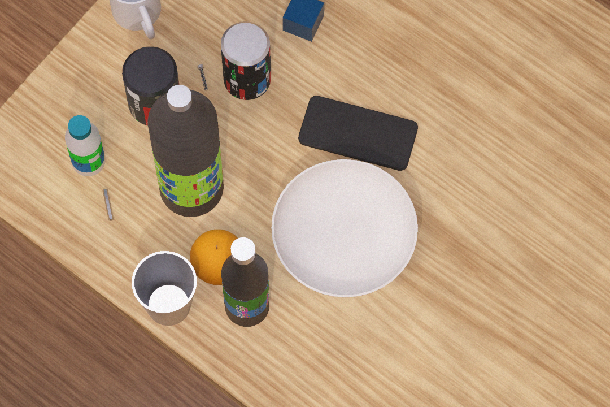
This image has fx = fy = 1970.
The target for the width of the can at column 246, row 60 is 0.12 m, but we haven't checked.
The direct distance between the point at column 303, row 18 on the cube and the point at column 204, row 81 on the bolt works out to 0.16 m.
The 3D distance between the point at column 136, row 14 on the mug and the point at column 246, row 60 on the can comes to 0.2 m.
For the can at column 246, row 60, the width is 0.07 m.
